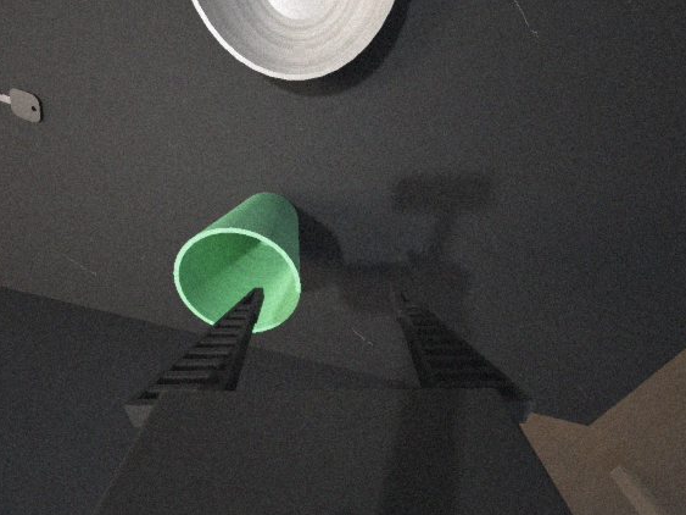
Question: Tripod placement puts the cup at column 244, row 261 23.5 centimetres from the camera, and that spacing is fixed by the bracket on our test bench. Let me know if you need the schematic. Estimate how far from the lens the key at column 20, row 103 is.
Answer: 19.9 centimetres

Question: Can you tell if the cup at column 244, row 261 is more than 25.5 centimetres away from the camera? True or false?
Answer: false

